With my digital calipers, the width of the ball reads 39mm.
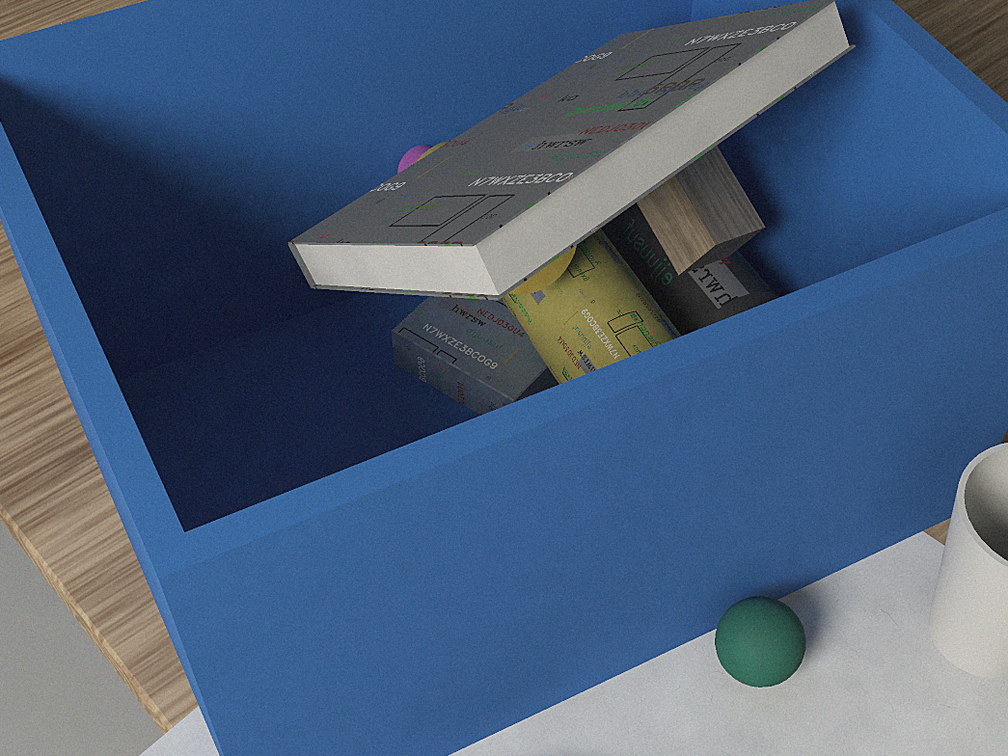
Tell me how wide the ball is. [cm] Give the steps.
Real size = 3.9 cm (your figure)
So the width is 3.9 cm.
